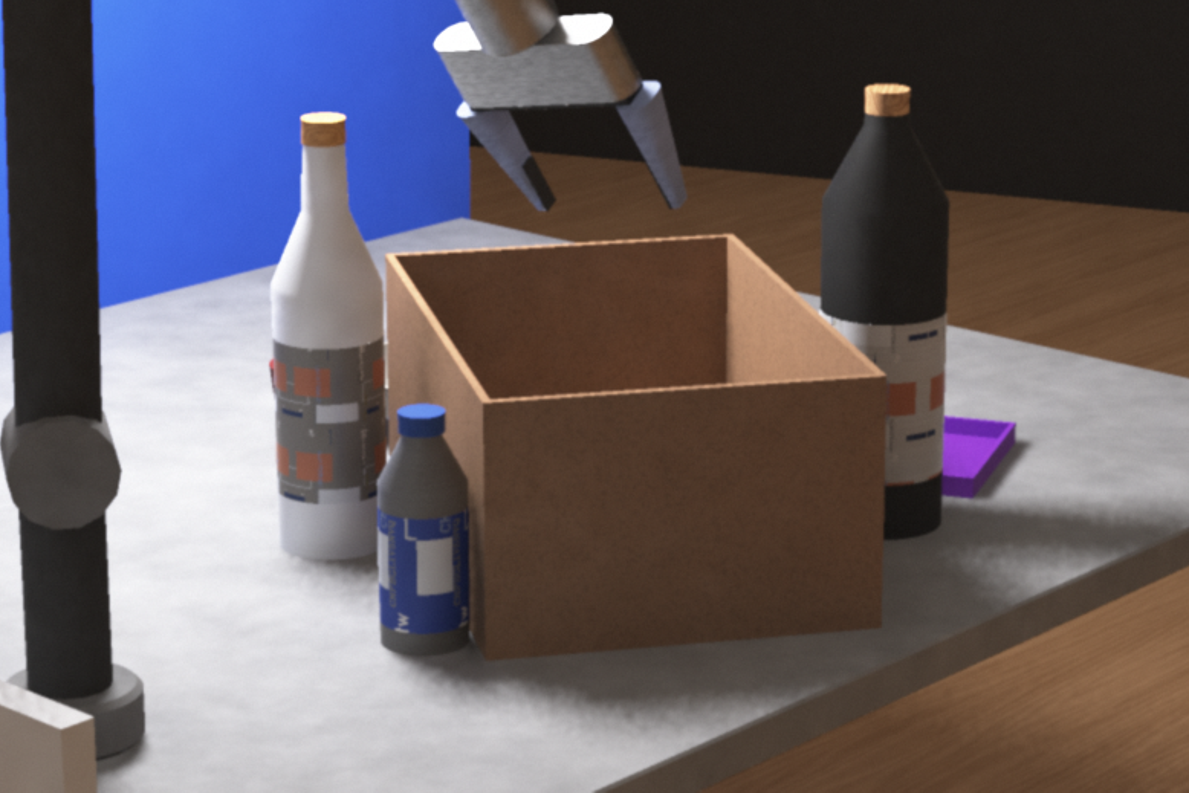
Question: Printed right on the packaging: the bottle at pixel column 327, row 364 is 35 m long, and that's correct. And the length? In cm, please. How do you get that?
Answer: 35 m can't be right, so I'll go by the picture.
Depth ≈ 226.0 cm
Edges: (322, 113), (334, 558)
Size in pixels = √((334 - 322)² + (558 - 113)²) = 445 px
Focal length ≈ 3340 px
Actual size = depth · size in pixels / focal length = 226.0 · 445 / 3340 = 30.1 cm
